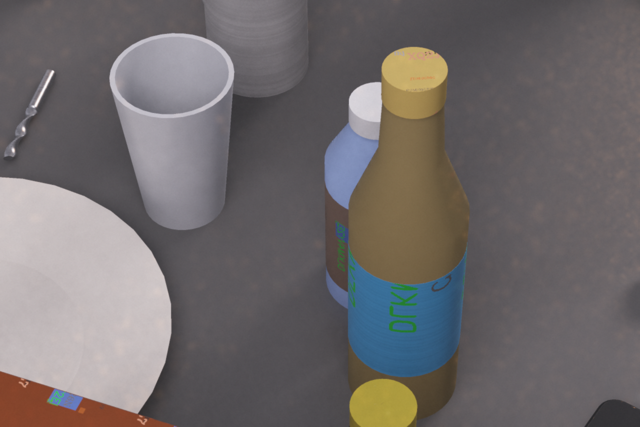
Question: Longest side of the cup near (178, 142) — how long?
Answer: Approximately 11.7 cm.

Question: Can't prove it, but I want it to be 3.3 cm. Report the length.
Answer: Approximately 11.7 cm.

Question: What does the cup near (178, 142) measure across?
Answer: Approximately 6.1 cm.

